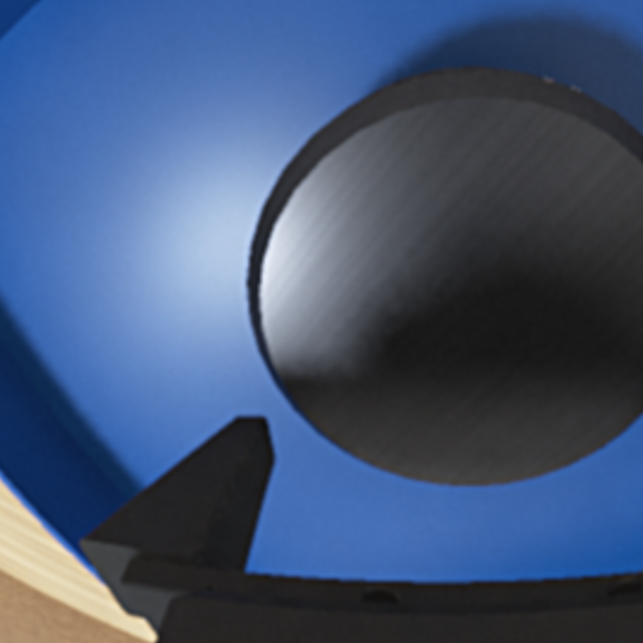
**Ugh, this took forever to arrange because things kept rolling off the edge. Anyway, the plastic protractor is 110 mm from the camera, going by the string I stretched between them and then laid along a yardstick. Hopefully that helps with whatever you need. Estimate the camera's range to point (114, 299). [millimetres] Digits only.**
144

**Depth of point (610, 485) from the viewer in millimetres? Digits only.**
144

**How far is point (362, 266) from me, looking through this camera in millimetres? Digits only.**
88

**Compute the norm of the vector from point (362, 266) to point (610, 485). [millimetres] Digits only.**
115

